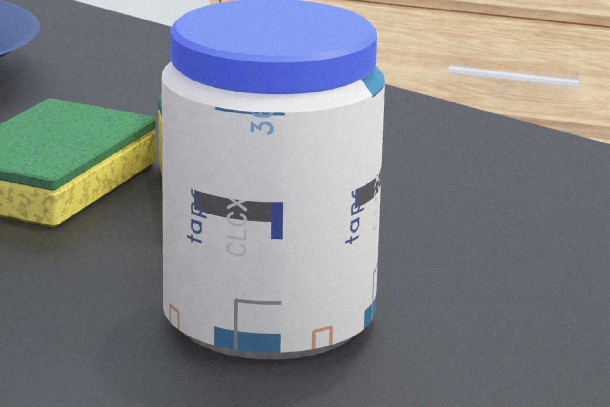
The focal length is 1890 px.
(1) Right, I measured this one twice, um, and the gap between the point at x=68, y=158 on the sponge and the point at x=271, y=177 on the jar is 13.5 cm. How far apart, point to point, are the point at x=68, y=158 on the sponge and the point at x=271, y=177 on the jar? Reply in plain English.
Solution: 13.5 cm
